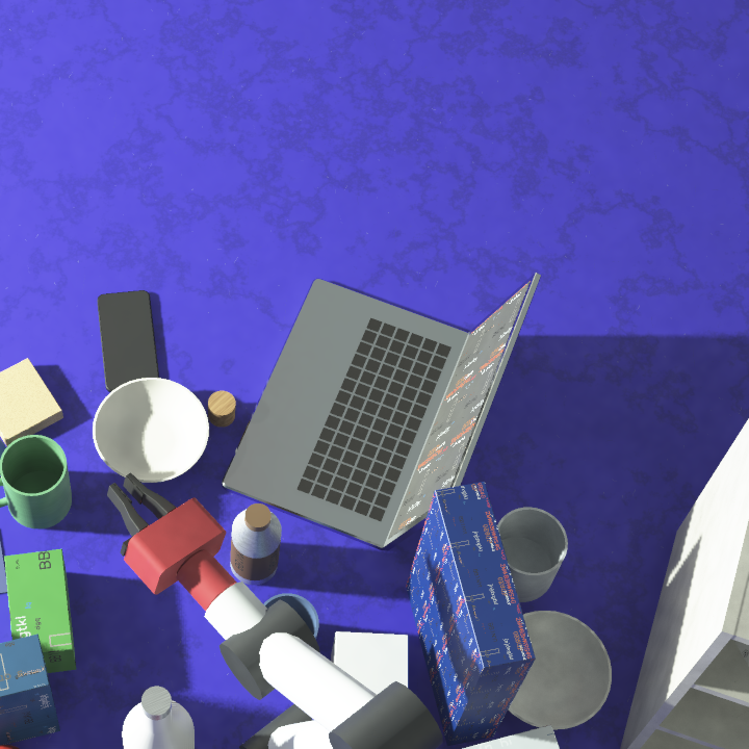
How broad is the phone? Width-wise, the phone comes in at 0.07 meters.
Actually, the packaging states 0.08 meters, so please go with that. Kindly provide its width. Width-wise, the phone comes in at 0.08 meters.
